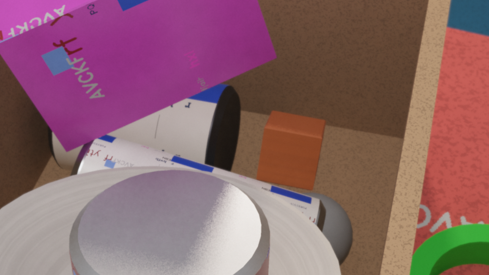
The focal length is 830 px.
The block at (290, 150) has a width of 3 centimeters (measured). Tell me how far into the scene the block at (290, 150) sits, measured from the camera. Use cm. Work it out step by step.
Actual size = 3.0 cm (given)
Opposite edges: (261, 144), (319, 155)
Size in pixels = sqrt((319 - 261)^2 + (155 - 144)^2) = 59 px
Depth = focal length * actual size / size in pixels = 830 * 3.0 / 59 = 42.2 cm
